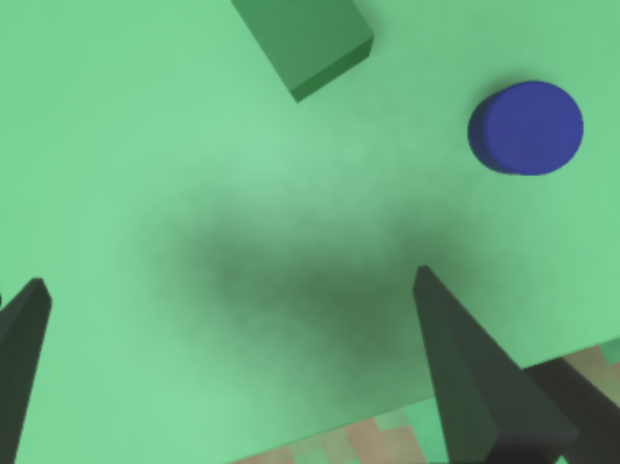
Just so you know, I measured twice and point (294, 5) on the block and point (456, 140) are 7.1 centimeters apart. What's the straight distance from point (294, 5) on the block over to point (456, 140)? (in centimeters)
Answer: 7.1
